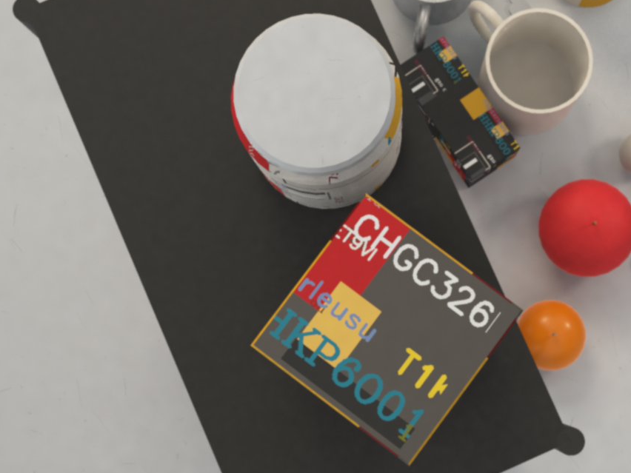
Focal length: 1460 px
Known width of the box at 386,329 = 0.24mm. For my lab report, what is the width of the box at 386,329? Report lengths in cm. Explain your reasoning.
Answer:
0.24mm can't be right, so I'll go by the picture.
Distance ~ 53.6 cm
Edge pixels: (308, 269), (466, 388)
Size in pixels = sqrt((466 - 308)**2 + (388 - 269)**2) = 198 px
Actual size = distance * size in pixels / focal length = 53.6 * 198 / 1460 = 7.3 cm
